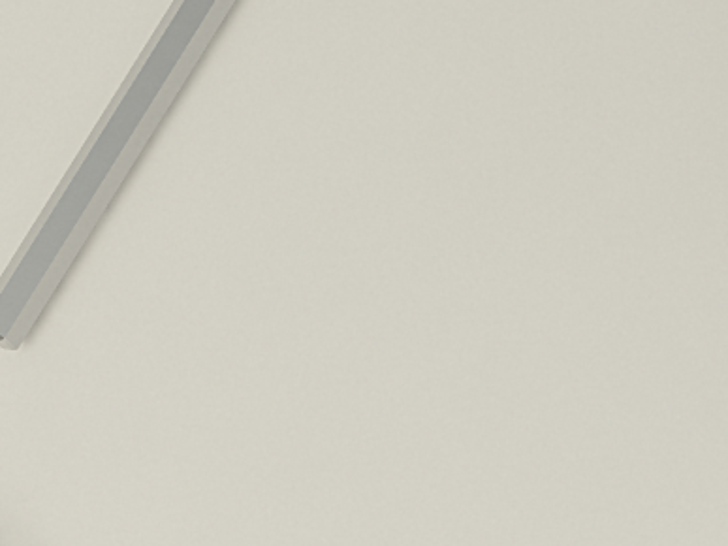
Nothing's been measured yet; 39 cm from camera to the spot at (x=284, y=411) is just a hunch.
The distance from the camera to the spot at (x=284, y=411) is 46 cm.
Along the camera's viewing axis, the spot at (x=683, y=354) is 46 cm out.
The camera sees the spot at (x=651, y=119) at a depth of 47 cm.
